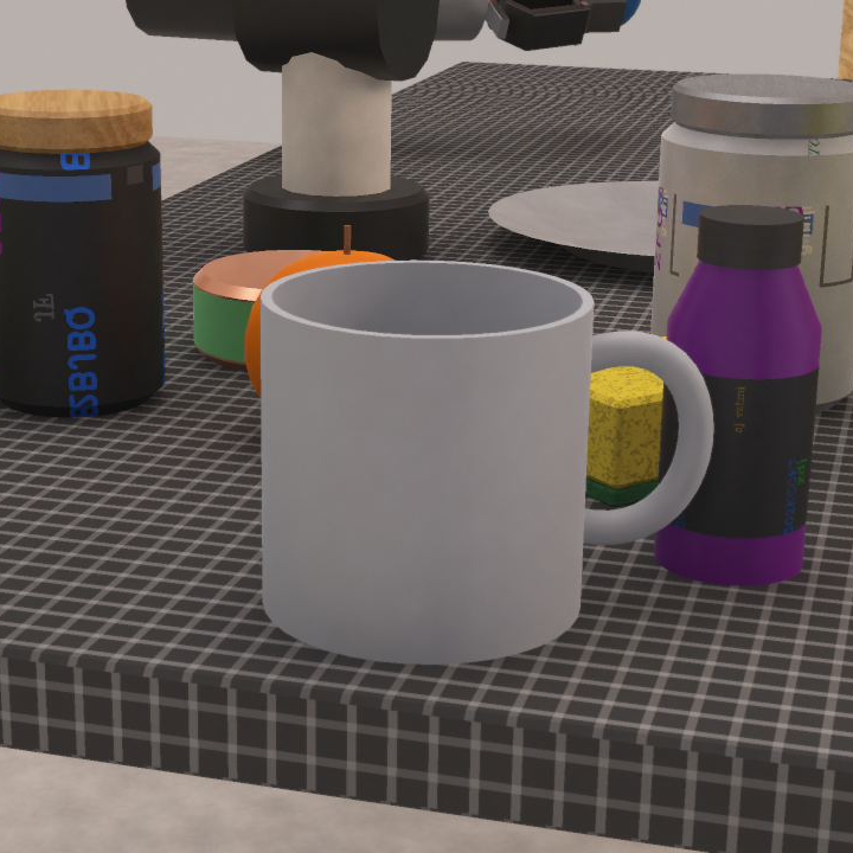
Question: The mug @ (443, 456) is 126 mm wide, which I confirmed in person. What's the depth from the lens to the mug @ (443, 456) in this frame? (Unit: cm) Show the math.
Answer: Real span ≈ 12.6 cm (as stated)
Opposite edges: (262, 462), (707, 462)
Span in the image = 707 - 262 = 445 px
Focal length ≈ 1950 px
Distance from the camera = focal length × real span / span in the image = 1950 × 12.6 / 445 = 55.2 cm
